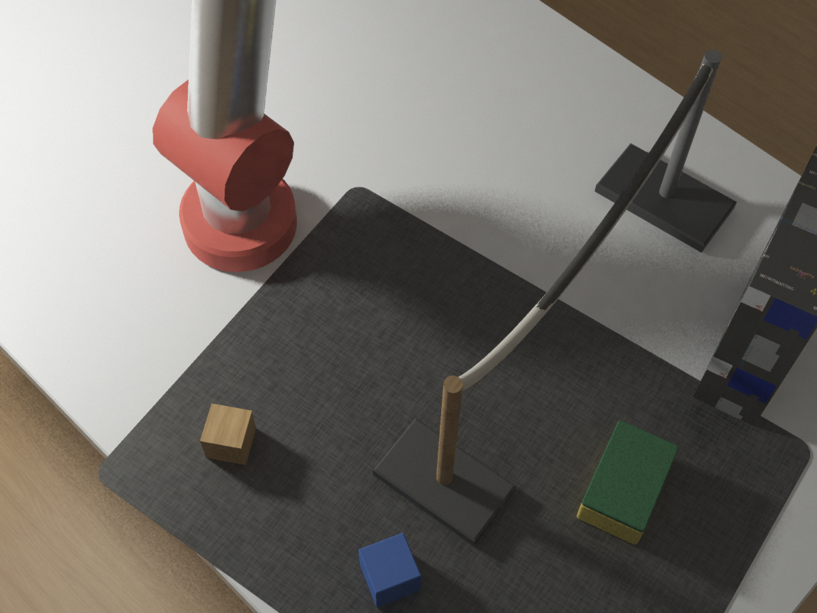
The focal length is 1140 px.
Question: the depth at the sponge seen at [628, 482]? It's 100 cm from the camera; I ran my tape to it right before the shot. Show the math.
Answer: Distance = 100.0 cm (given)
There's nothing to calculate: the depth is 100.0 cm.
